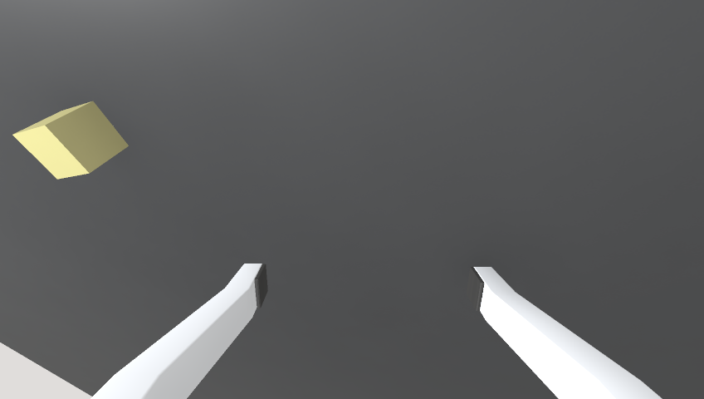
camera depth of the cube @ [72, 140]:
15.4 centimetres
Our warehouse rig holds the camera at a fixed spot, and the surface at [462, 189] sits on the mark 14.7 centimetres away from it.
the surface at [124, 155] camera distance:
18.5 centimetres
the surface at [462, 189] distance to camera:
14.7 centimetres
